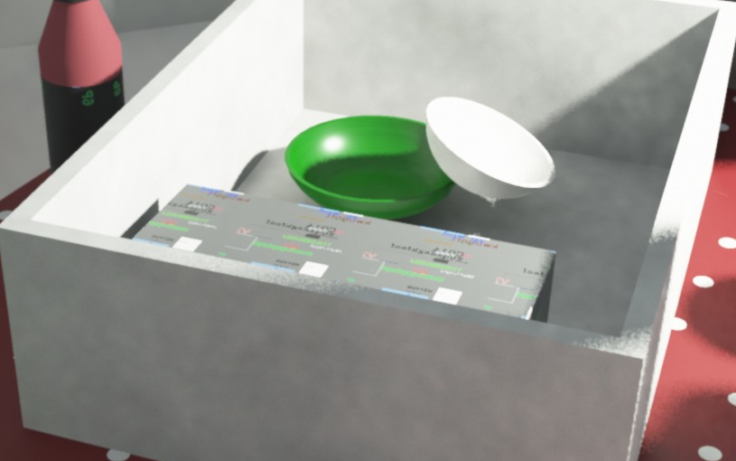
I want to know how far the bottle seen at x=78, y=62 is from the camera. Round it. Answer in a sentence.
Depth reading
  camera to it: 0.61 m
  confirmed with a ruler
It's 0.61 m, as stated.
